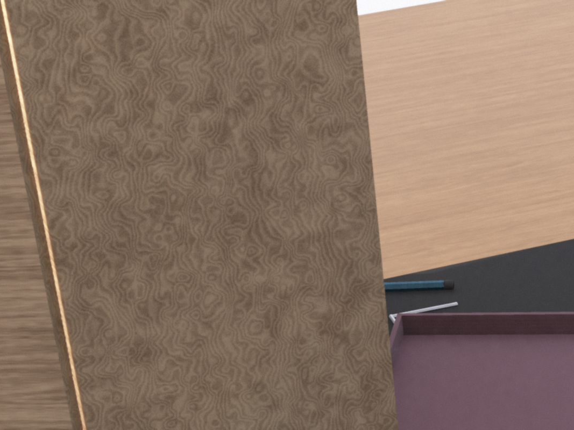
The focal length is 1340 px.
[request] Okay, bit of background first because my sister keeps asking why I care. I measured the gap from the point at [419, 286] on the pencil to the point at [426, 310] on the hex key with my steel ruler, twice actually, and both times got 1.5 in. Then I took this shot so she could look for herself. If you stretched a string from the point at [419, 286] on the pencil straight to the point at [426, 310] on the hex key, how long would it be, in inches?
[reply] It's 1.5 in, as stated.
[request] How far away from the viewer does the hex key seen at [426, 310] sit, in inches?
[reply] The depth is 39.6 in.
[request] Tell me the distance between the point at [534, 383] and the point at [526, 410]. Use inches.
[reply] Straight line: 1.4 in.
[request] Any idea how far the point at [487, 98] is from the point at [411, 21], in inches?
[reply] 40.2 in
